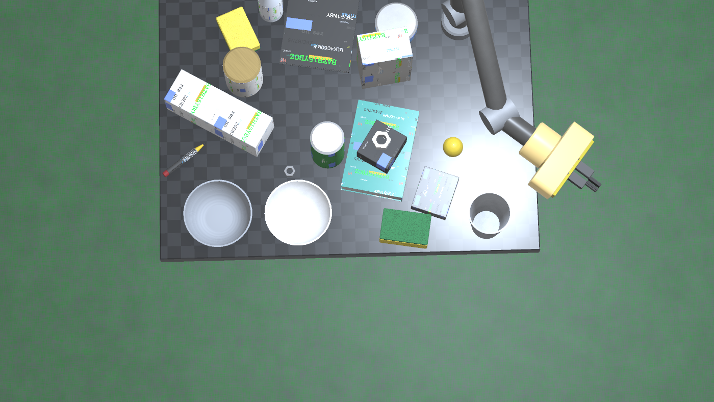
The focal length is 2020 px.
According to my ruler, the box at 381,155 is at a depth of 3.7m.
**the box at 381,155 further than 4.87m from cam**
no

